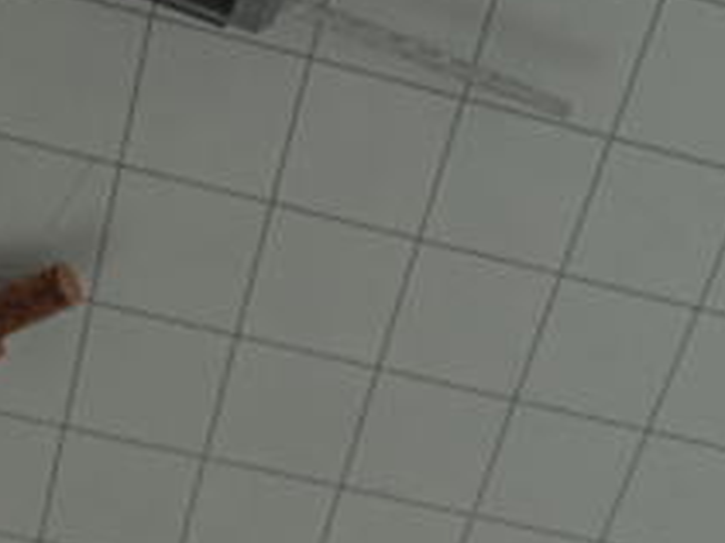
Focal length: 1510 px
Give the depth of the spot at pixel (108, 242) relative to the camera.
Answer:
389 millimetres
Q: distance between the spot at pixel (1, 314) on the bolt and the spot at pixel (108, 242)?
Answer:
32 millimetres
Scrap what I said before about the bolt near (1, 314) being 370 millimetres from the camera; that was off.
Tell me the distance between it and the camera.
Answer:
380 millimetres
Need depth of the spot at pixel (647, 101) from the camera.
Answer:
377 millimetres
